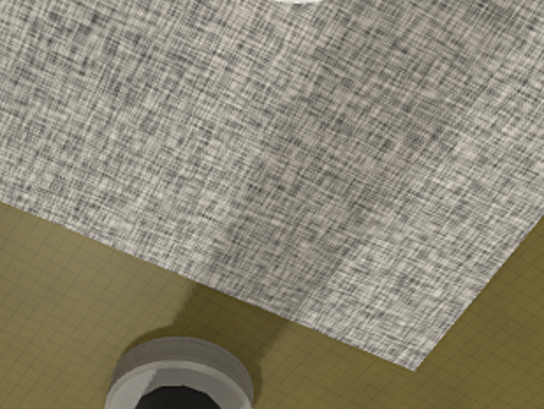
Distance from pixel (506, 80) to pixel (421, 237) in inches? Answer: 4
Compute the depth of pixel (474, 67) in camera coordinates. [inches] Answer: 16.4
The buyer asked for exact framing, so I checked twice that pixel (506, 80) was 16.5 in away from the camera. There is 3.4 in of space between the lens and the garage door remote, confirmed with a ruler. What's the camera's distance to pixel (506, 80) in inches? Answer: 16.5
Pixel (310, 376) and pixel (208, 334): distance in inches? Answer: 2.8
